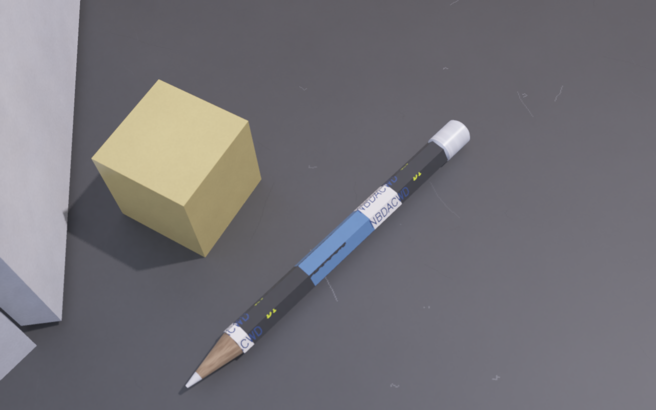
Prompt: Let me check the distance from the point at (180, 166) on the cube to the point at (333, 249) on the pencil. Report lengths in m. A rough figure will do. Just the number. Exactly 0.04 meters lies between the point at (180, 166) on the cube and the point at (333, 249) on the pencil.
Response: 0.04

